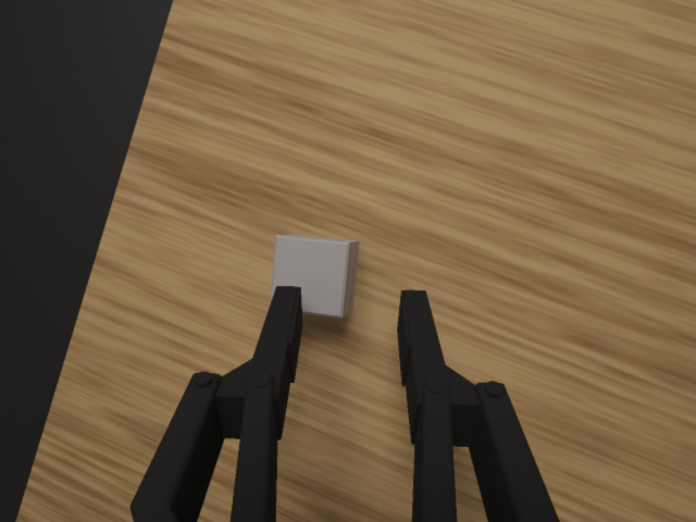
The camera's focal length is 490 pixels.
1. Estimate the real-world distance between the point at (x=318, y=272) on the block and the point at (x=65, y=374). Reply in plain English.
Estimated: 14 centimetres.
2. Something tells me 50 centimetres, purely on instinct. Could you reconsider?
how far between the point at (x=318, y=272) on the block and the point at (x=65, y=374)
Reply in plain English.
Around 14 centimetres, point to point.
